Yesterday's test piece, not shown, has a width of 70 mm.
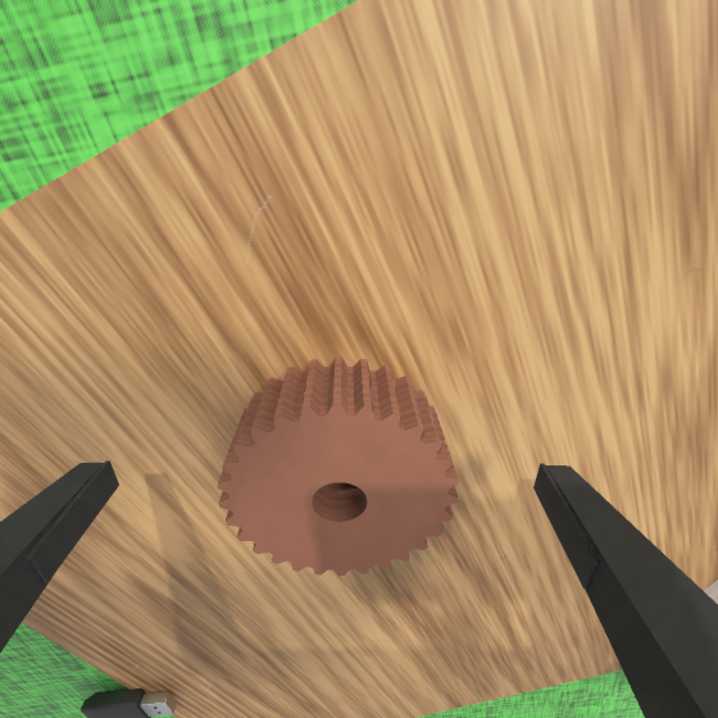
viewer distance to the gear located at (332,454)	90 mm
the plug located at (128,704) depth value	178 mm
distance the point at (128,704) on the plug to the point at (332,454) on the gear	188 mm
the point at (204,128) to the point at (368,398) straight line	64 mm
